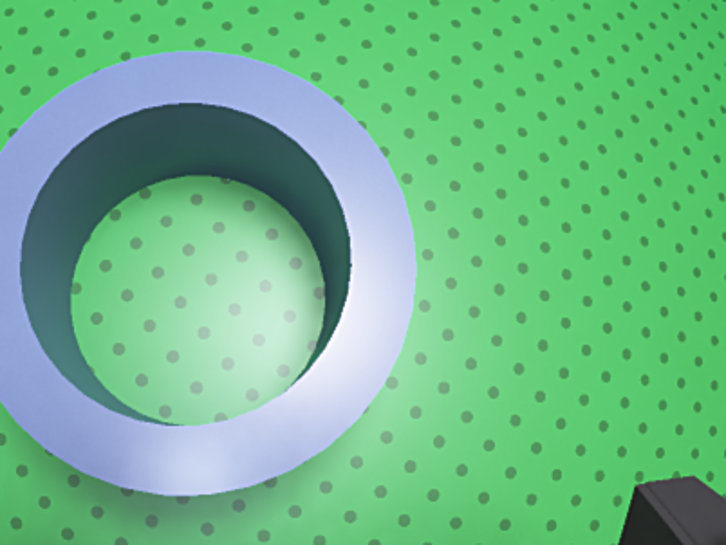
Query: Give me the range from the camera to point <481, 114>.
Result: 8.6 inches
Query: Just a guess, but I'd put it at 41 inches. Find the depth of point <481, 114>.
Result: 8.6 inches
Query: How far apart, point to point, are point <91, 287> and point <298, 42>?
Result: 4.2 inches
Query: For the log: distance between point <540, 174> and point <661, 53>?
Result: 3.5 inches
